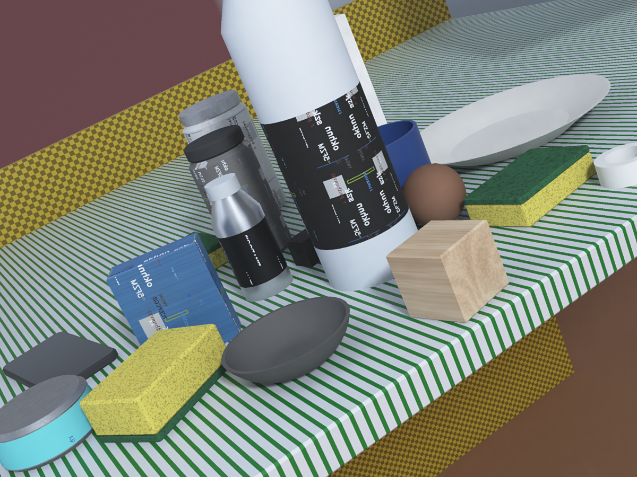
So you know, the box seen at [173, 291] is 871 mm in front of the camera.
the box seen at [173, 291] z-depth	871 mm
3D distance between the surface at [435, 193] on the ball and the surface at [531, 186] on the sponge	102 mm
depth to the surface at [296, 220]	1183 mm
